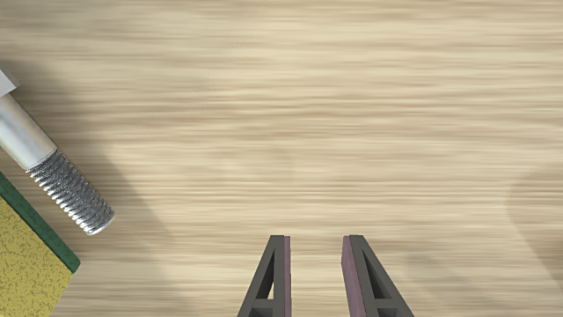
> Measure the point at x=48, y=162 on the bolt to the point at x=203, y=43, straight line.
2.4 inches
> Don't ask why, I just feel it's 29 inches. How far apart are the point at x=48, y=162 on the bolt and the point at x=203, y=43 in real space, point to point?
2.4 inches
